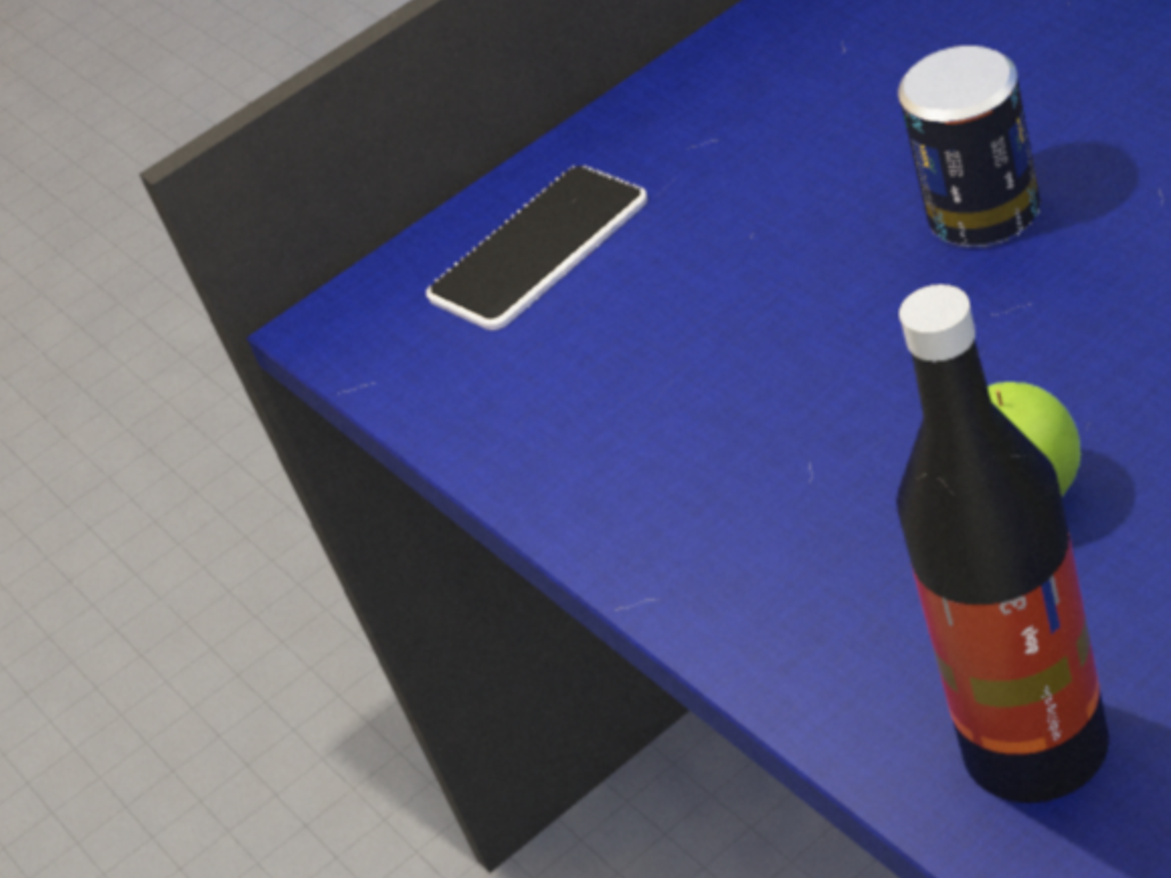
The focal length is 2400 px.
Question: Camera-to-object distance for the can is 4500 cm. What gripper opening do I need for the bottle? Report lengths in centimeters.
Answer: Roughly 7 cm.

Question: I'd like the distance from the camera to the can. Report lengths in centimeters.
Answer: It looks closer to 148 cm, so I'd double-check that 4500 cm.

